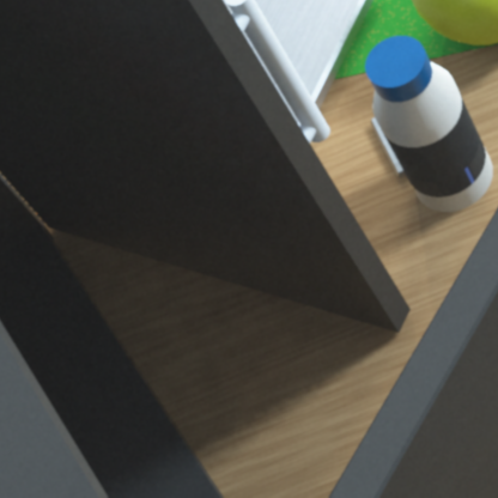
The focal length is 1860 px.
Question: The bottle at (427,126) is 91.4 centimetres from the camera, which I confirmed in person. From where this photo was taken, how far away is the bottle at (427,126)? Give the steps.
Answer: Distance from the camera ~ 91.4 cm (as stated)
No estimate is needed, so the answer is 91.4 cm.
